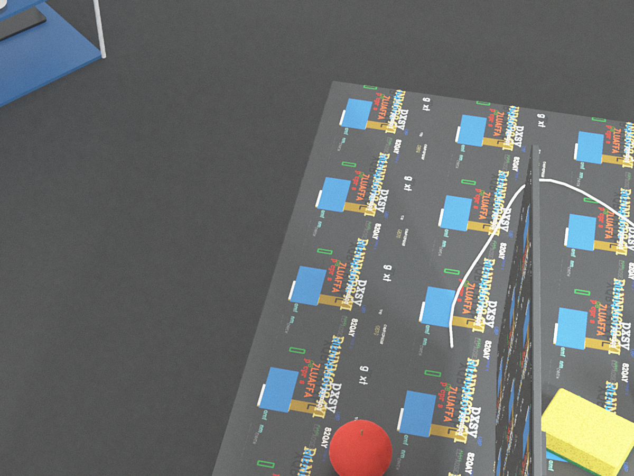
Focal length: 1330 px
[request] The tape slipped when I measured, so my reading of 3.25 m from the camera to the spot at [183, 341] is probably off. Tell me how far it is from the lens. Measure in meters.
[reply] about 2.66 m
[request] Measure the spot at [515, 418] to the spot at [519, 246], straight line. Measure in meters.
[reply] about 0.22 m
